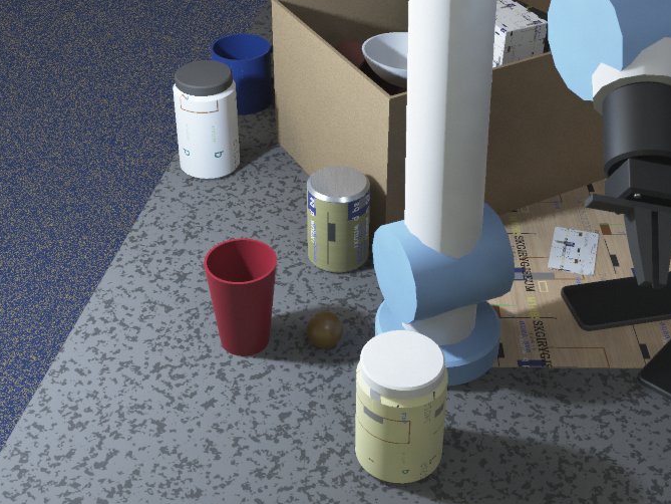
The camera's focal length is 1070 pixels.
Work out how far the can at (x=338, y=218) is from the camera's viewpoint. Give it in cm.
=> 123 cm
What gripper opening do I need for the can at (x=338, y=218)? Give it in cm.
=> 7.1 cm
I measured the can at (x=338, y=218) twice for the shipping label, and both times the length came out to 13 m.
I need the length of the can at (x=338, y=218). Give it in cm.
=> About 12.6 cm, going by the photo. Is 13 m a typo?
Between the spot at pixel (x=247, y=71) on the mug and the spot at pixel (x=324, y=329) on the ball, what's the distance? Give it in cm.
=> 52 cm
